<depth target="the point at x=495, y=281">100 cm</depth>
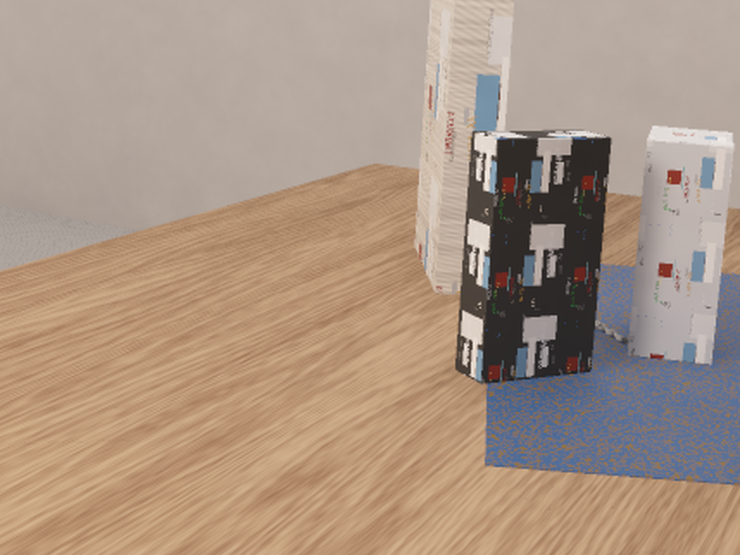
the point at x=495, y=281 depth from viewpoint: 100 cm
